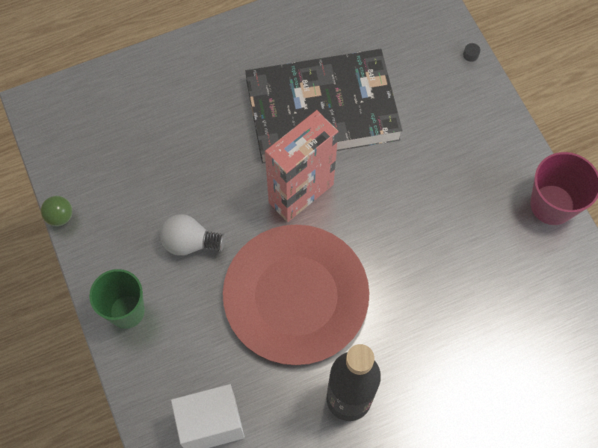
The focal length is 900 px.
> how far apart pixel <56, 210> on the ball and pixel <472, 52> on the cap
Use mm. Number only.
655
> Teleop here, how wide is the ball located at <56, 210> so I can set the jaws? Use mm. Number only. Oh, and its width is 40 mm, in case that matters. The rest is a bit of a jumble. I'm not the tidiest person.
40
